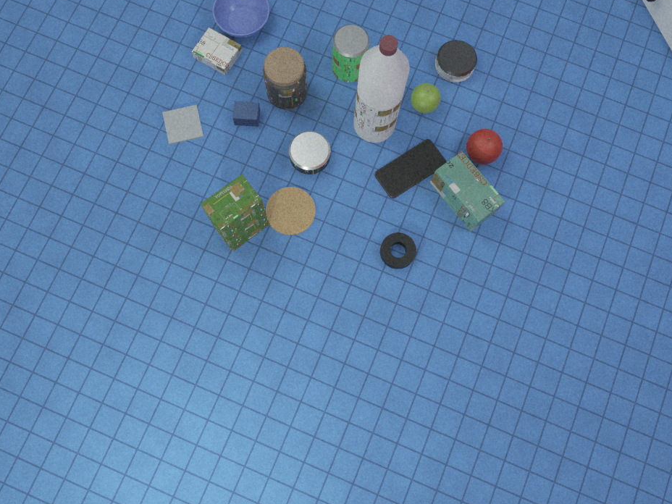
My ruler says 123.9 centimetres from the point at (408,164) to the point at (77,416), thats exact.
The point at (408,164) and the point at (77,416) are 123.9 centimetres apart.
